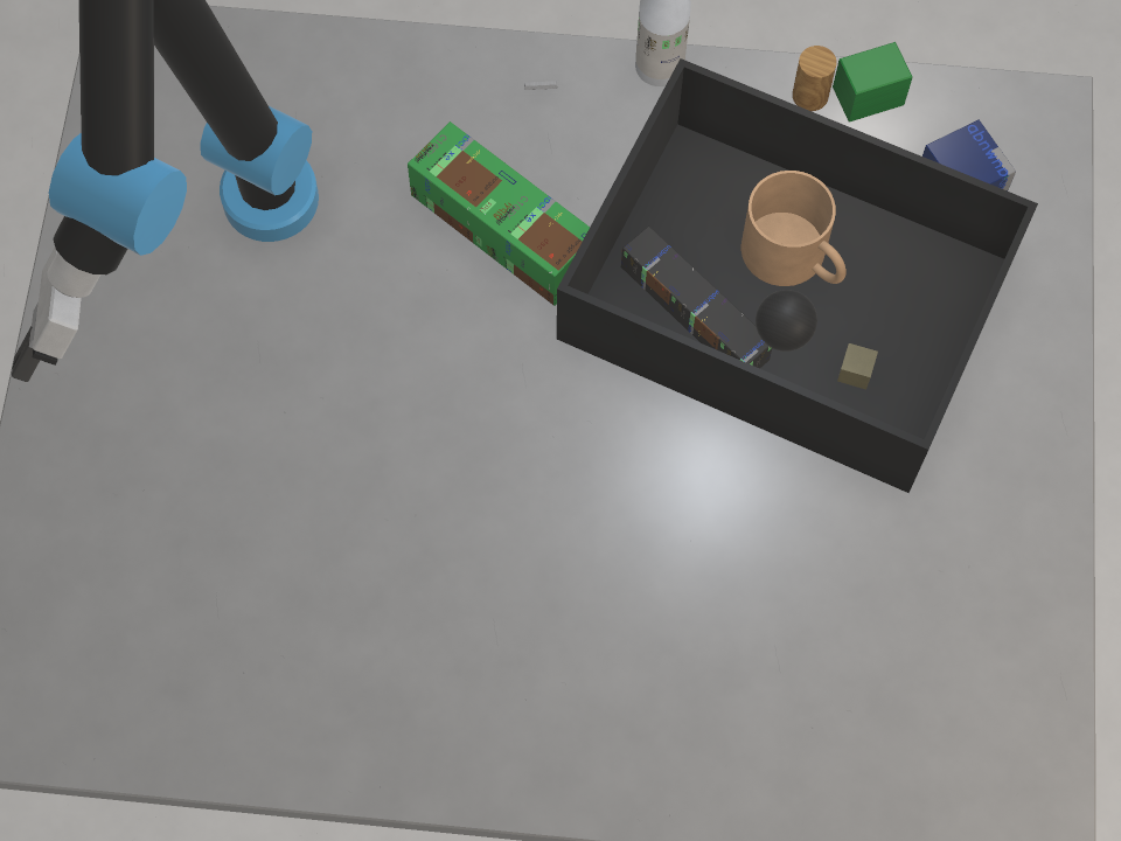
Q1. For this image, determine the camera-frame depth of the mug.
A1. ~2.24 m

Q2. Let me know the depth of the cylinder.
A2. ~2.24 m

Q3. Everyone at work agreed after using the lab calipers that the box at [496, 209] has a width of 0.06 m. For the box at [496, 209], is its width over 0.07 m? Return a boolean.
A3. false

